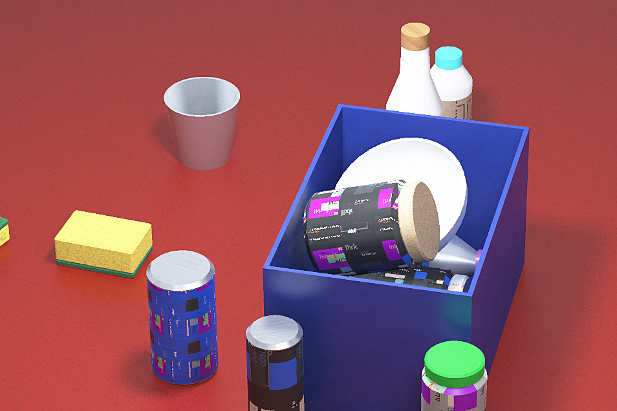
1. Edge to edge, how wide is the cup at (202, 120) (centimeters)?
7
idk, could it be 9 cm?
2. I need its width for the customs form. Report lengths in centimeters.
7
